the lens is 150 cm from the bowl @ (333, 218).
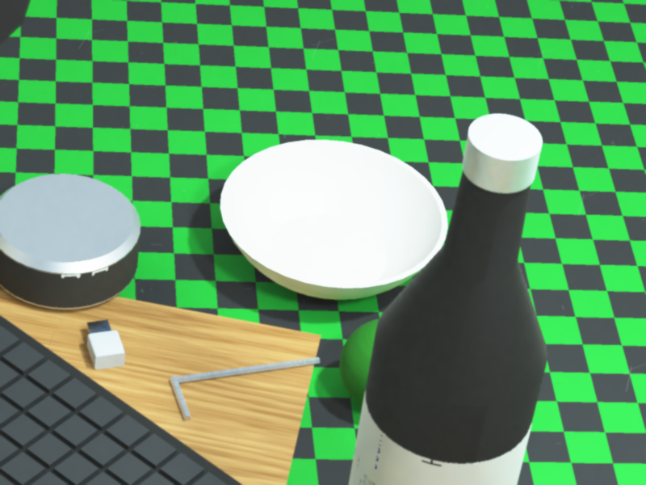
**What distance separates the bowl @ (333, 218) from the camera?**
150 cm

